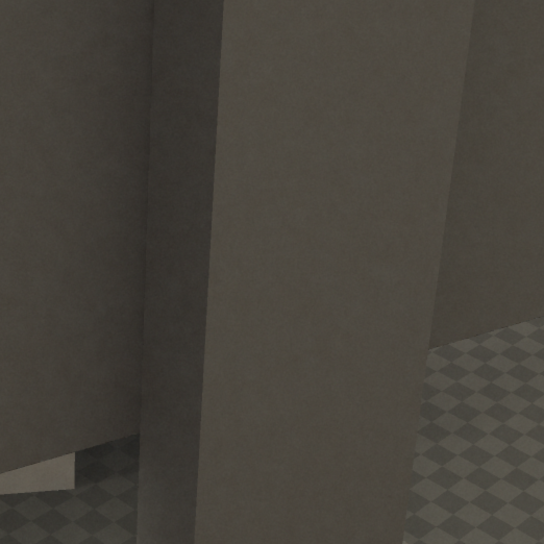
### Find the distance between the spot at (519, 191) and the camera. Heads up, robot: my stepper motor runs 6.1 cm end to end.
I'd estimate 37.9 cm.

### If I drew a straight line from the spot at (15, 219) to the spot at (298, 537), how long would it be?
Approximately 9.7 cm.

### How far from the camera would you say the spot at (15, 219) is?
30.9 cm.

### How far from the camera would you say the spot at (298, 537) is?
About 35.4 cm.

